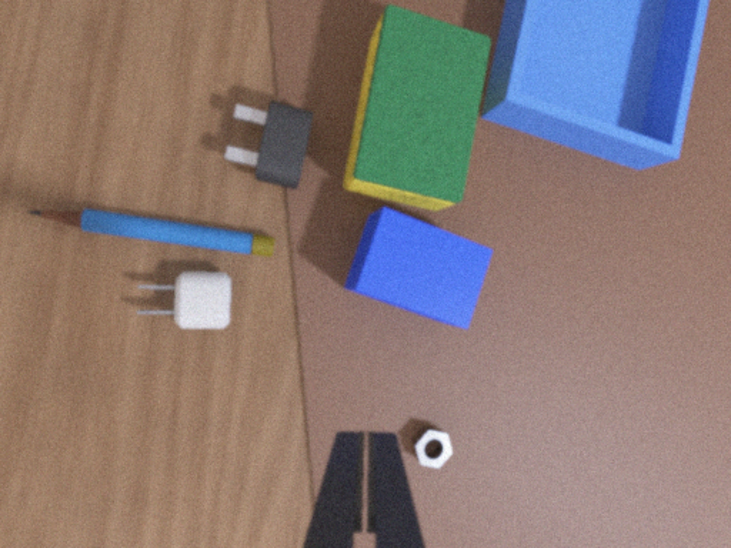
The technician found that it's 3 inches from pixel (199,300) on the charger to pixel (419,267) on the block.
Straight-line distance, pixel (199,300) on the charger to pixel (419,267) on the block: 3 inches.
